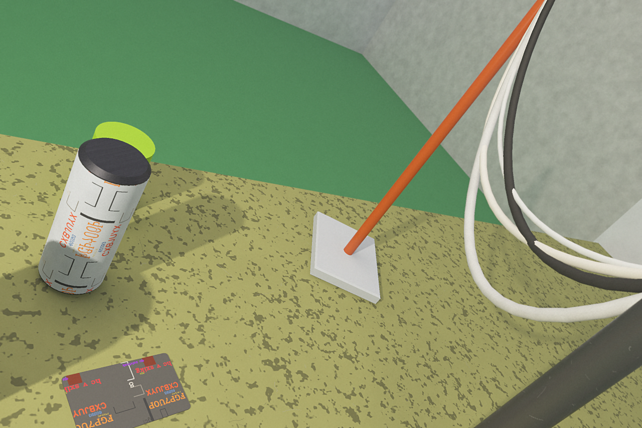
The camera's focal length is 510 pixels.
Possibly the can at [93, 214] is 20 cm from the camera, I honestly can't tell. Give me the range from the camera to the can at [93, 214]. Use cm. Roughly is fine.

~38 cm

